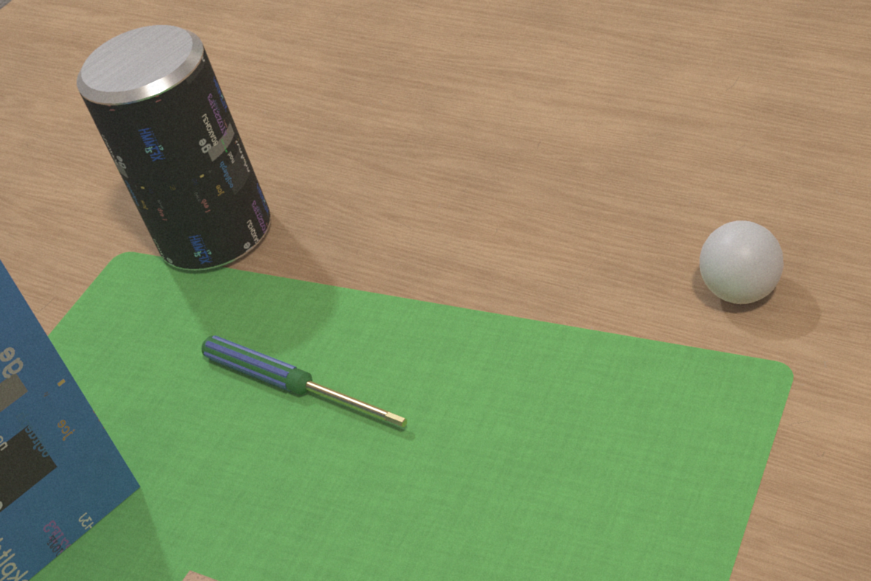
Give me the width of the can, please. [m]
0.064
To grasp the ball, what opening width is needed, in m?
0.039
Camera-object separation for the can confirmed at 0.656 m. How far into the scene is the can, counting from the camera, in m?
0.656
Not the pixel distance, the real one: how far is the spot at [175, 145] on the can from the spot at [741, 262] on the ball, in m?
0.291
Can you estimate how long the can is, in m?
0.134
